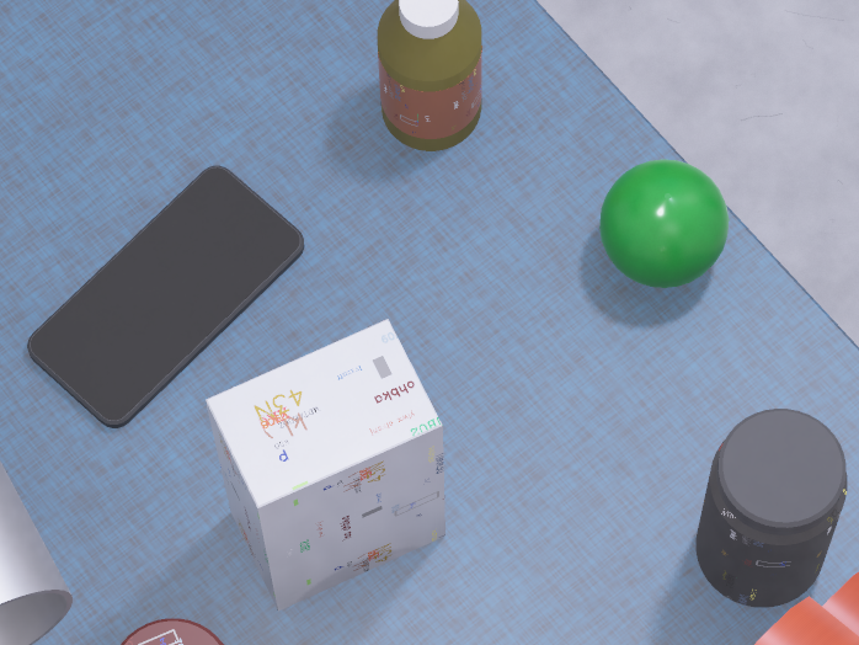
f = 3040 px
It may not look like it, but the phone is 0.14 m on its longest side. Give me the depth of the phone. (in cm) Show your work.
Physical span ≈ 14.0 cm, as given
Opposite edges: (67, 390), (263, 200)
Span in the image = √((263 − 67)² + (390 − 200)²) = 273 px
Depth = focal length × physical span / span in the image = 3040 × 14.0 / 273 = 155.9 cm
